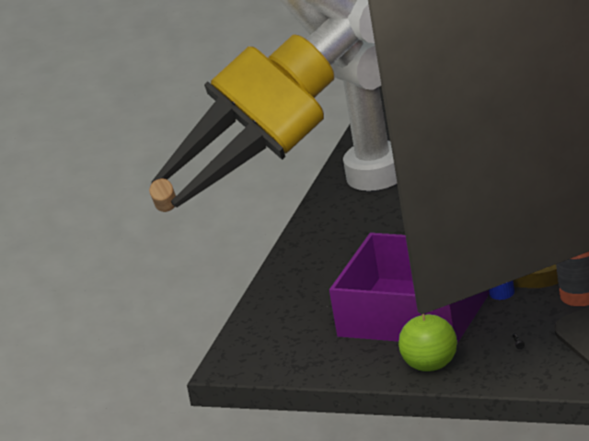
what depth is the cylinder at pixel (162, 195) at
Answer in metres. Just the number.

3.59

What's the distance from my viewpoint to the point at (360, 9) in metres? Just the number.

3.64

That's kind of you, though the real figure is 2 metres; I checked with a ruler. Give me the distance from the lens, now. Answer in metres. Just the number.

2

